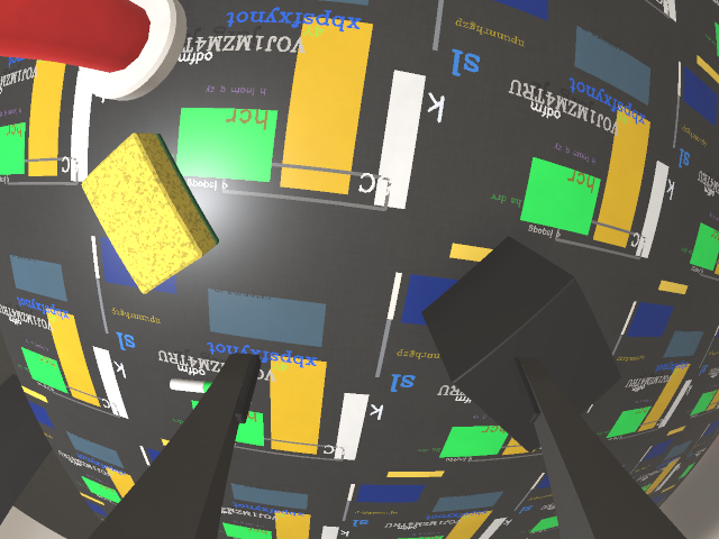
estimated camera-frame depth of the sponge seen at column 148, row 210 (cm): 18.4
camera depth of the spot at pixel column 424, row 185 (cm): 22.2
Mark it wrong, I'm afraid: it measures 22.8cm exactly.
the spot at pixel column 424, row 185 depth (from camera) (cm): 22.8
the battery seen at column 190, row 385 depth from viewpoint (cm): 26.8
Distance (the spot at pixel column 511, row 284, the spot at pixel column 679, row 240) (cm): 25.5
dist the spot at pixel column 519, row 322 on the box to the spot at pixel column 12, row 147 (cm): 44.8
